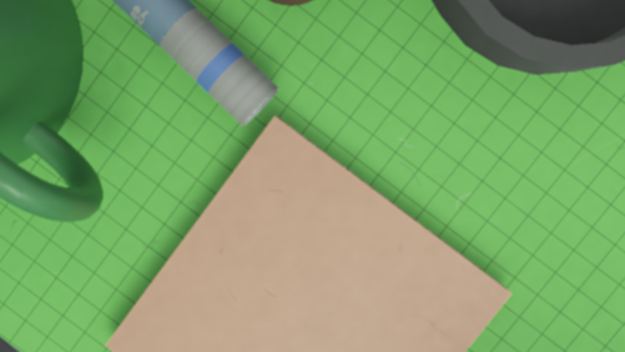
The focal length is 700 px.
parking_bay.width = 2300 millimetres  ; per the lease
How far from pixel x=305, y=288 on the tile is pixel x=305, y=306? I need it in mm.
6

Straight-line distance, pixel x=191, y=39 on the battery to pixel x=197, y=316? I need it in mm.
96

